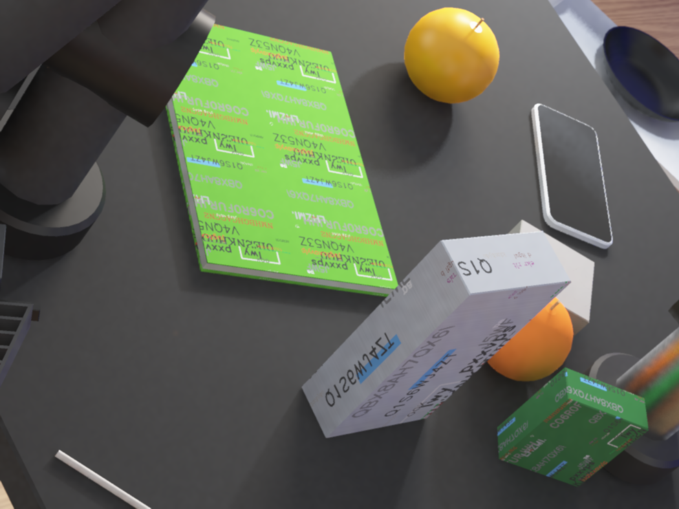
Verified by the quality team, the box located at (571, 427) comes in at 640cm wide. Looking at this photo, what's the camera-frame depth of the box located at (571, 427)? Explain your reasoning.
640cm can't be right, so I'll go by the picture.
Actual size ~ 9.3 cm
Edge pixels: (528, 468), (618, 388)
Apparent size = sqrt((618 - 528)**2 + (468 - 388)**2) = 120 px
Focal length ~ 1610 px
Depth = focal length * actual size / apparent size = 1610 * 9.3 / 120 = 124.8 cm
